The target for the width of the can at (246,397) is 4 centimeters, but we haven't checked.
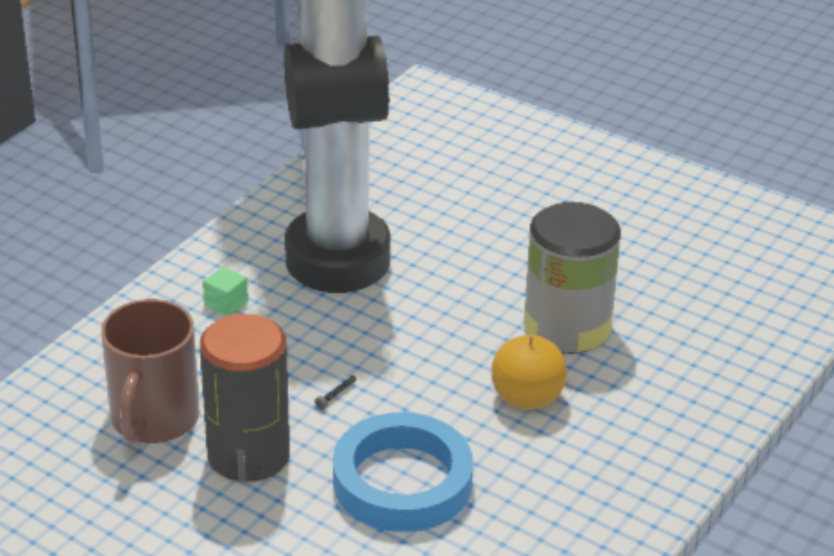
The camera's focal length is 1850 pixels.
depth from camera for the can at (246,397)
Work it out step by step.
Actual size ≈ 6.4 cm
Opposite edges: (202, 400), (286, 395)
Size in the image = √((286 - 202)² + (400 - 395)²) = 84 px
Distance from the camera = focal length × actual size / size in the image = 1850 × 6.4 / 84 = 141.0 cm
